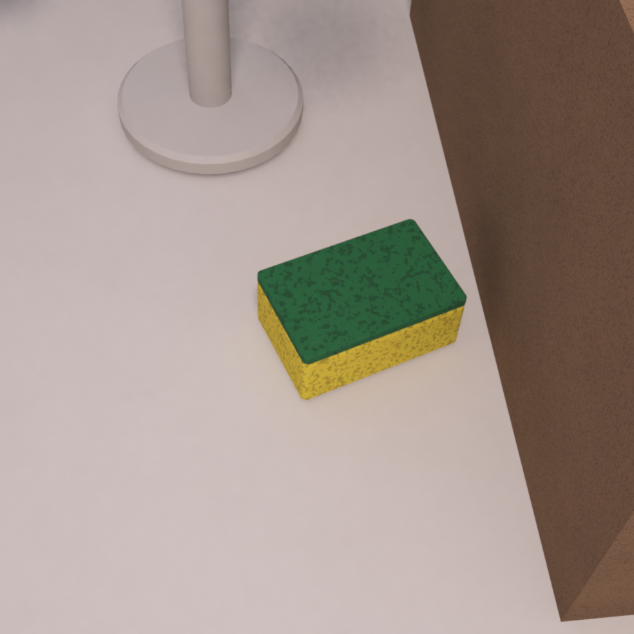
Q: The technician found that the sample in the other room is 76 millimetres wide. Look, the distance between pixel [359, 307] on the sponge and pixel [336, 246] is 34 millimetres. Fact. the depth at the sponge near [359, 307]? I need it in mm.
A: about 434 millimetres
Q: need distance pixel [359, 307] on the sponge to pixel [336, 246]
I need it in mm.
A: 34 millimetres
